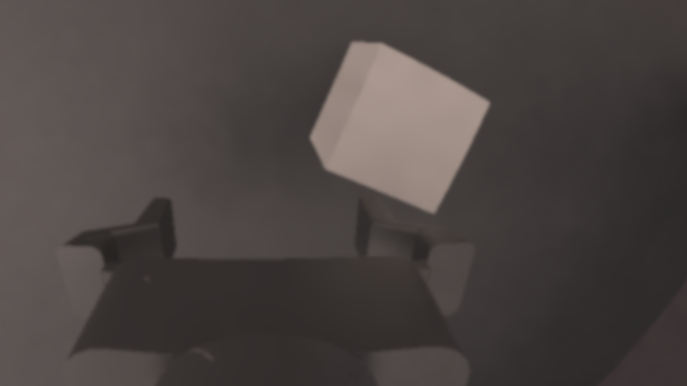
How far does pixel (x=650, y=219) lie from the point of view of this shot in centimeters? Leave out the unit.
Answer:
28.1
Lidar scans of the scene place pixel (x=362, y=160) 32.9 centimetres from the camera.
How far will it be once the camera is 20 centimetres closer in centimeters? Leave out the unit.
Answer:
12.9
